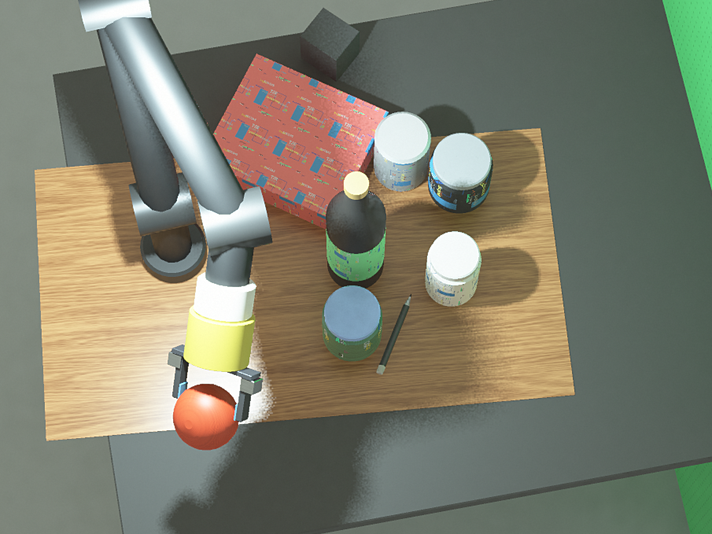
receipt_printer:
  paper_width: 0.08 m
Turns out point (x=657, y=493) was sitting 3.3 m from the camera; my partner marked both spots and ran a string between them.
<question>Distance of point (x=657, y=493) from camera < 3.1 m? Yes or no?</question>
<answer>no</answer>
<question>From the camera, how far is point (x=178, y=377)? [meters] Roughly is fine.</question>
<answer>about 2.4 m</answer>
